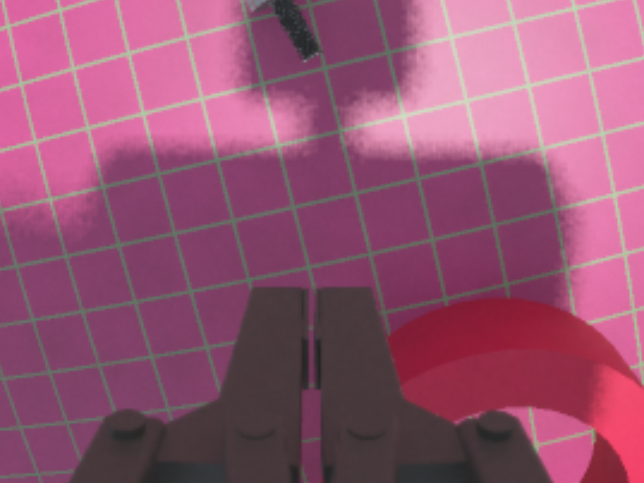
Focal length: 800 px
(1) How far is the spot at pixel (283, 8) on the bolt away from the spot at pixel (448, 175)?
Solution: I'd say 74 millimetres.
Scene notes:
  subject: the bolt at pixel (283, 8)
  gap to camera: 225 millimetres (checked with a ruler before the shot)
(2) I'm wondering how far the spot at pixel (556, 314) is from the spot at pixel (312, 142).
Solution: It comes to 94 millimetres.
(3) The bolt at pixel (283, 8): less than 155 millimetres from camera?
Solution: nope
